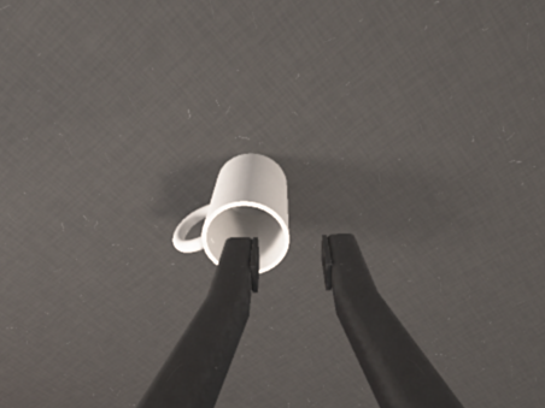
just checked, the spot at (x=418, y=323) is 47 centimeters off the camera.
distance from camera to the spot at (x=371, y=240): 42 centimeters.
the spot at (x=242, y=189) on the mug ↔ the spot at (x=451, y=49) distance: 20 centimeters.
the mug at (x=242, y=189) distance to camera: 31 centimeters.
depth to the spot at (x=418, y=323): 47 centimeters.
